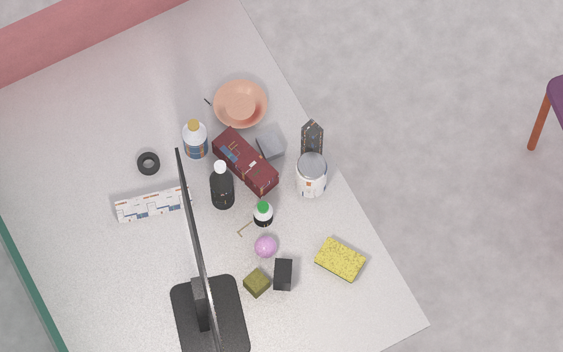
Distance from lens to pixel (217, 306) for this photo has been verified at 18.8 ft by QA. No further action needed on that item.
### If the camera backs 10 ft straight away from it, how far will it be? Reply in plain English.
That comes to 28.8 ft.

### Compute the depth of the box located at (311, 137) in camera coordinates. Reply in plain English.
Depth: 18.7 ft.

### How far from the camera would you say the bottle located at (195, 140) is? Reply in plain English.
Depth: 19 ft.

